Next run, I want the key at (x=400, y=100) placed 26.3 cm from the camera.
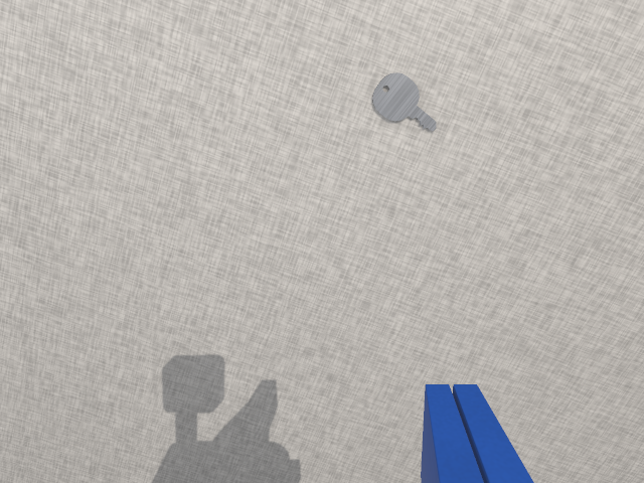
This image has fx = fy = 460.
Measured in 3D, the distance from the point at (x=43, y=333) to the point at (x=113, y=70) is 20.9 cm.
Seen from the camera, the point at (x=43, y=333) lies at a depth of 36.1 cm.
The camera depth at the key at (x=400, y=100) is 29 cm.
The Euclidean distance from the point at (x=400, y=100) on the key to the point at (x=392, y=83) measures 1.2 cm.
